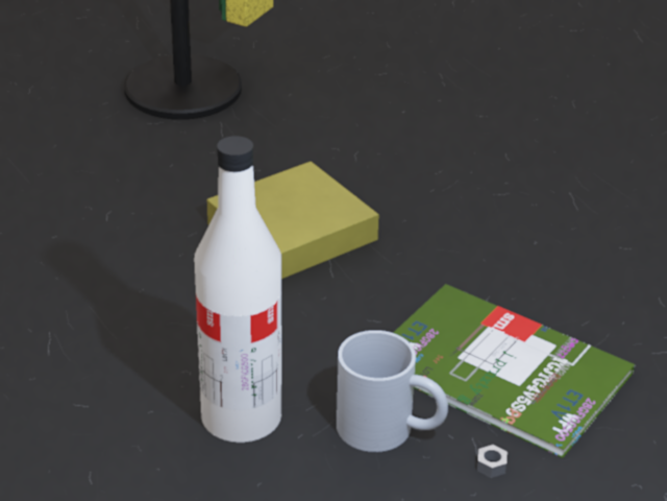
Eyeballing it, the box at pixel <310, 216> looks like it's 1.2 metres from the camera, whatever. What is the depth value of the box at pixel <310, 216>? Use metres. 1.58 metres
